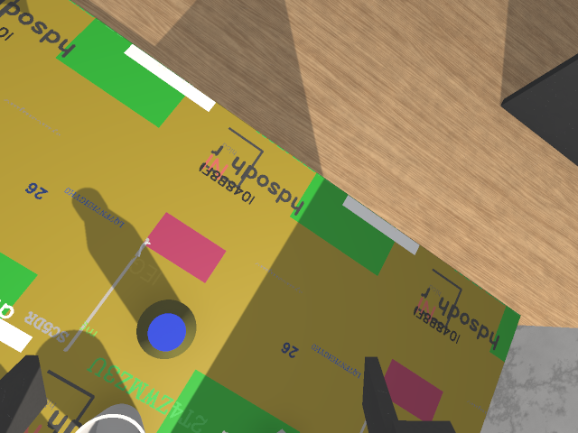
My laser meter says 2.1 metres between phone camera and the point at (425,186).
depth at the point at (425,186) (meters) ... 2.1
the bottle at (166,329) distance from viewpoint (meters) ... 0.448
